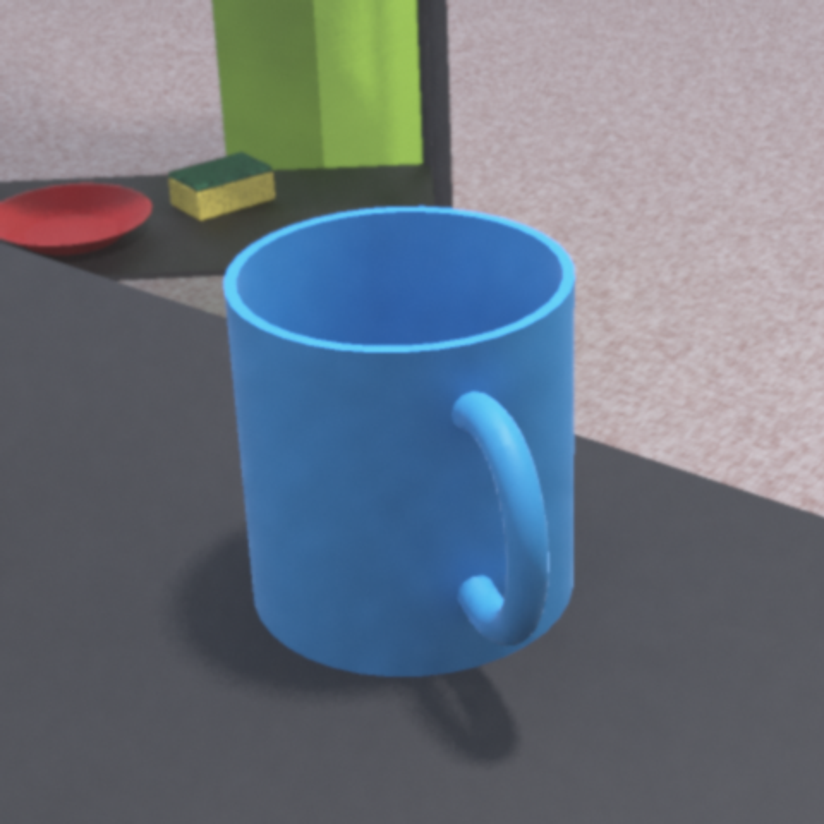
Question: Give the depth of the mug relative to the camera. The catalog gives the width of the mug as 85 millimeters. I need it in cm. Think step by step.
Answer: True size = 8.5 cm (your figure)
Opposite edges: (239, 442), (572, 442)
Apparent size = 572 - 239 = 333 px
Focal length ≈ 1800 px
Distance = focal length × true size / apparent size = 1800 × 8.5 / 333 = 45.9 cm
